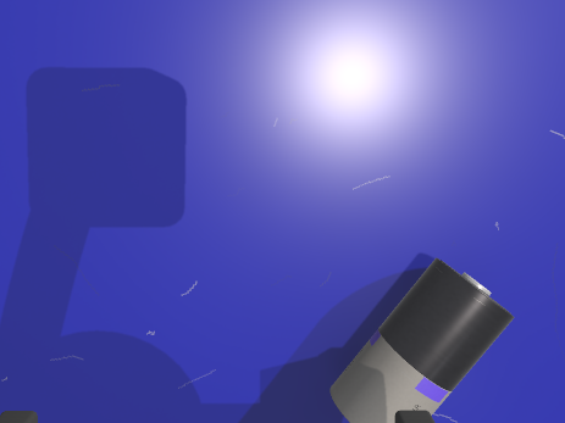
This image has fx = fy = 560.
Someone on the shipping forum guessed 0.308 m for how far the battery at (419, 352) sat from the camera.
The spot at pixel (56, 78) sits 0.156 m from the camera.
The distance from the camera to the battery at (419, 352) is 0.149 m.
